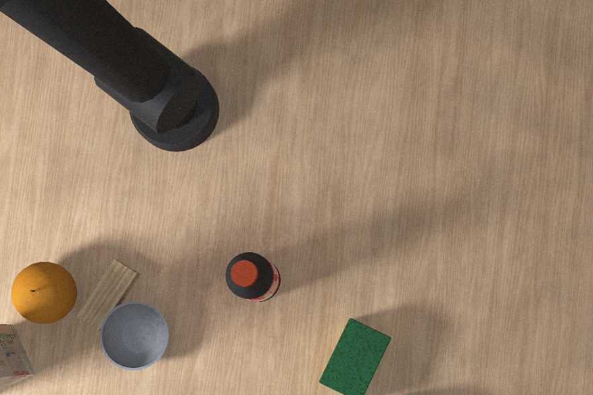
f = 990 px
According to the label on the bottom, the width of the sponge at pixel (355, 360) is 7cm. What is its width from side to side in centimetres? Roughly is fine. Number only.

7

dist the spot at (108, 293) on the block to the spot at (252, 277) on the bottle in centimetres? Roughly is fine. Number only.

28

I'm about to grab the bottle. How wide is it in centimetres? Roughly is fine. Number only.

7

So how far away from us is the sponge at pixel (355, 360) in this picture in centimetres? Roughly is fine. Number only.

153

